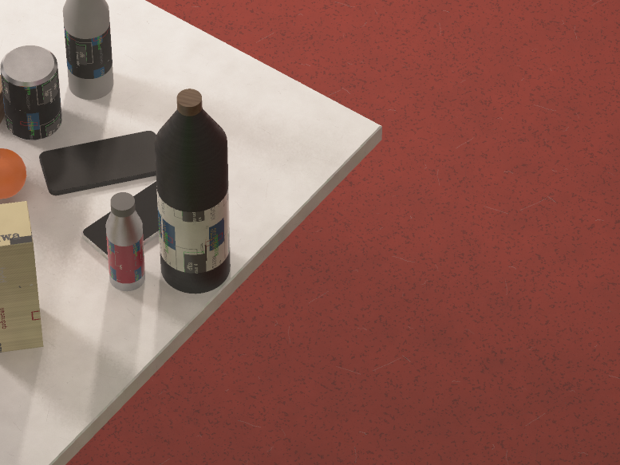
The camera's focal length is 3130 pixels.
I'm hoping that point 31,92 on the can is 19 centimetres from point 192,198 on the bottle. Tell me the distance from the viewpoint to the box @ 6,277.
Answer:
376 centimetres
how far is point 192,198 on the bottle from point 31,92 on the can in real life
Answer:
35 centimetres
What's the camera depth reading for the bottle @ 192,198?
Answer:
379 centimetres
